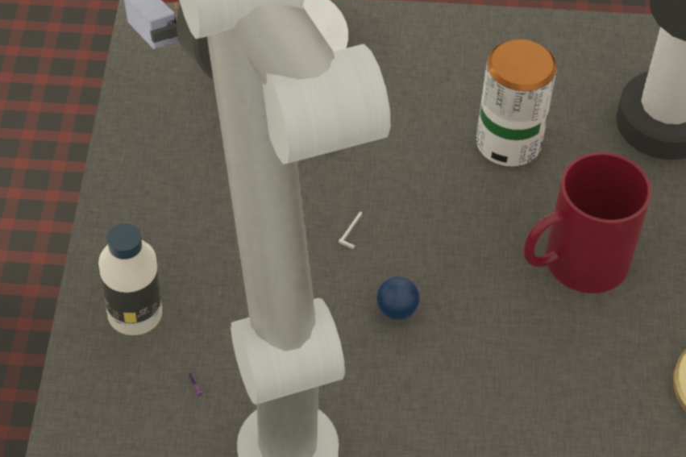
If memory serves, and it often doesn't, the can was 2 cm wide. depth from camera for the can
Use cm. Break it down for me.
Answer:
Actual span ≈ 6.4 cm
Edges: (482, 96), (548, 109)
Span in the image = √((548 − 482)² + (109 − 96)²) = 67 px
Focal length ≈ 1570 px
Distance = focal length × actual span ÷ span in the image = 1570 × 6.4 ÷ 67 = 150.0 cm
